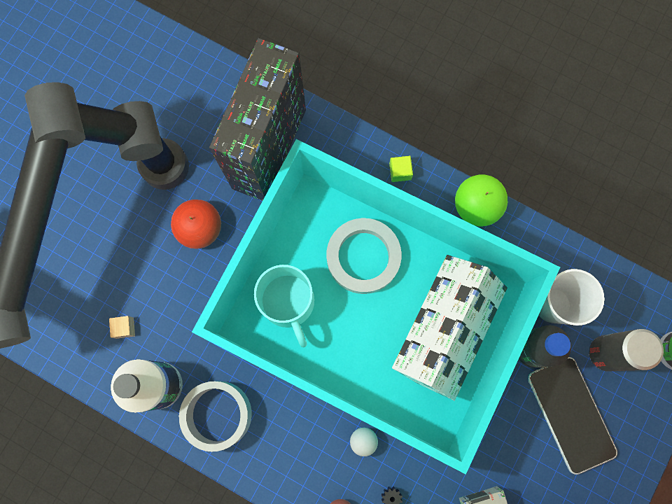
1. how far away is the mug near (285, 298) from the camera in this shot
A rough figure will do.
~105 cm
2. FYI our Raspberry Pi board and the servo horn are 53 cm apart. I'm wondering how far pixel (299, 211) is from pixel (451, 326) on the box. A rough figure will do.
~30 cm
